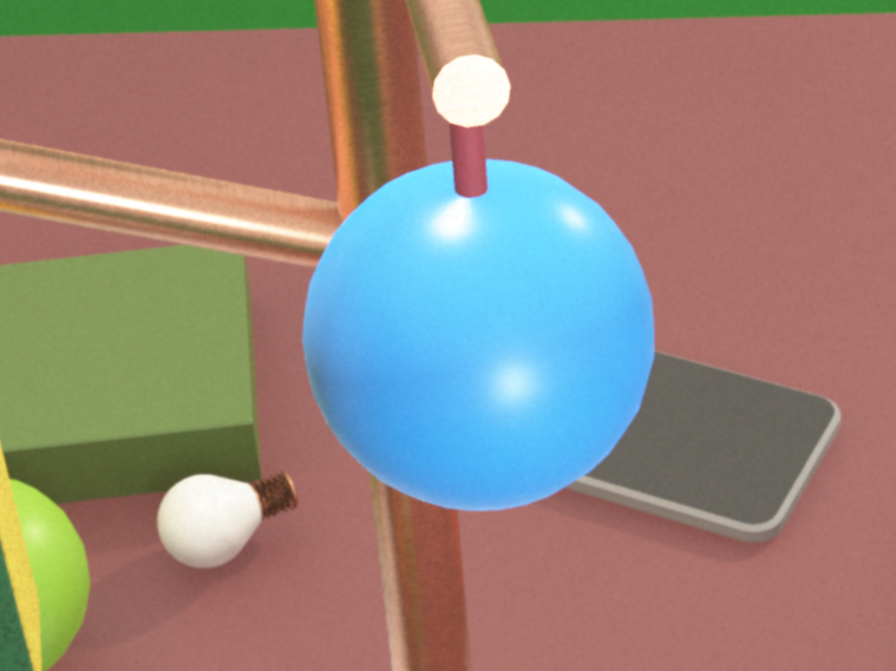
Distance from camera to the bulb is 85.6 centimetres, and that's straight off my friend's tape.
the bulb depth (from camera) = 85.6 centimetres
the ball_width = 3.9 centimetres
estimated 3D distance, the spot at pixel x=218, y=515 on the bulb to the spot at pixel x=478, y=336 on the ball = 59.6 centimetres
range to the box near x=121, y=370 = 91.6 centimetres
